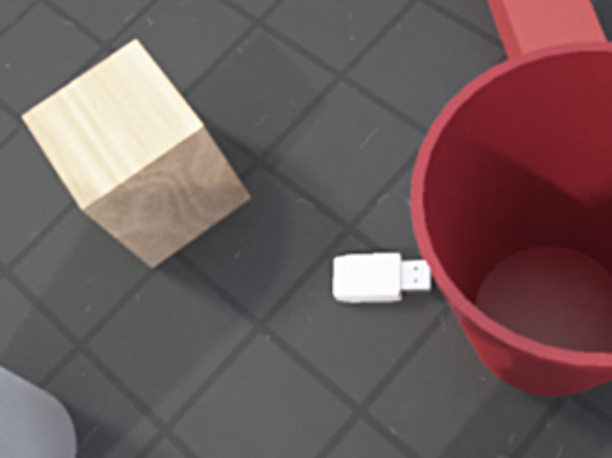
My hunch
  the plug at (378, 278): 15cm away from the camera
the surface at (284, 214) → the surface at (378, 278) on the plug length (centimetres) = 5.8
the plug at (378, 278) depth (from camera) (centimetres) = 25.5
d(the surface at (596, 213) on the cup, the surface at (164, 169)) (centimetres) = 16.1
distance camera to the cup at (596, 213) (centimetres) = 22.2
